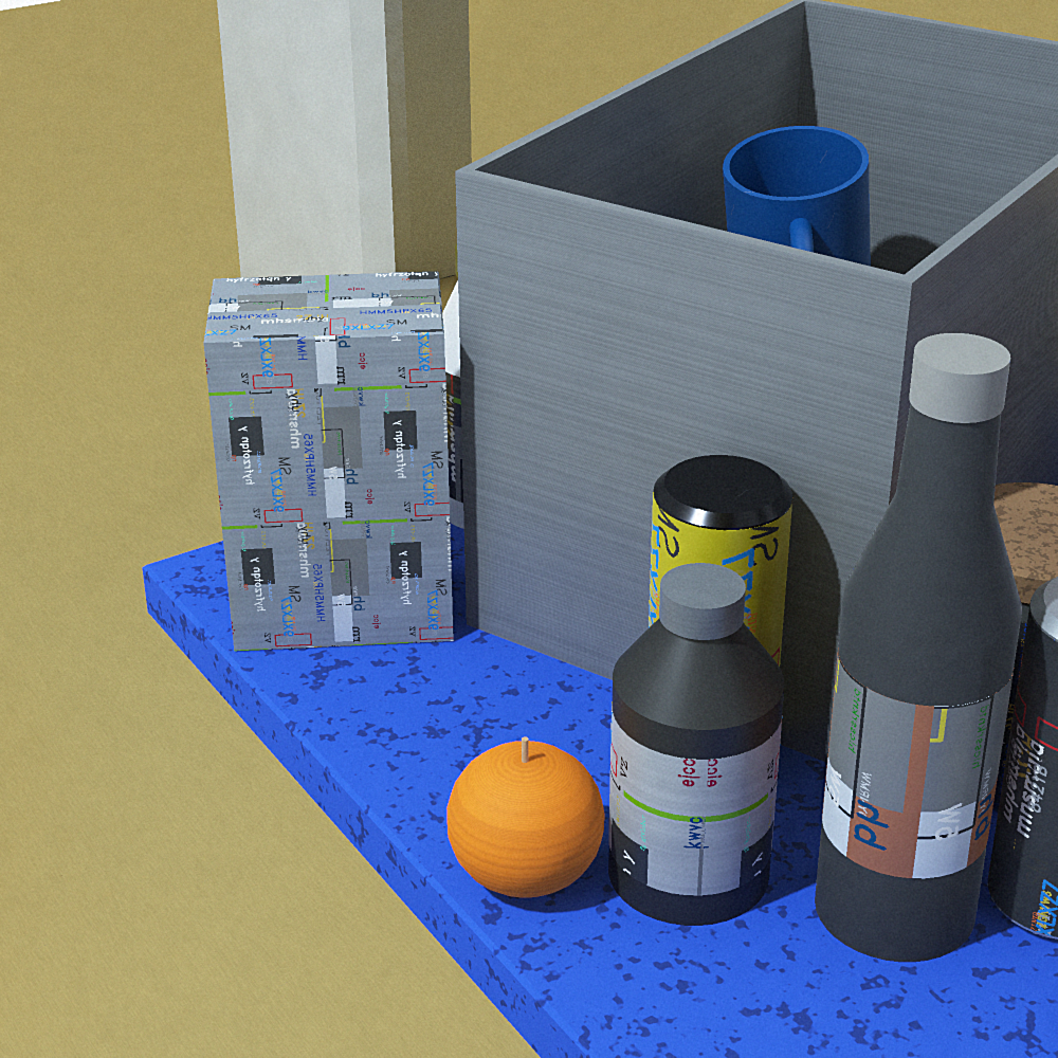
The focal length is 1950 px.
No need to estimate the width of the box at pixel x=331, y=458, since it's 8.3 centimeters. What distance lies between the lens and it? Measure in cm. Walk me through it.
Actual size = 8.3 cm (given)
Edges: (216, 465), (446, 457)
Size in the image = √((446 − 216)² + (465 − 457)²) = 230 px
Depth = focal length × actual size / size in the image = 1950 × 8.3 / 230 = 70.4 cm
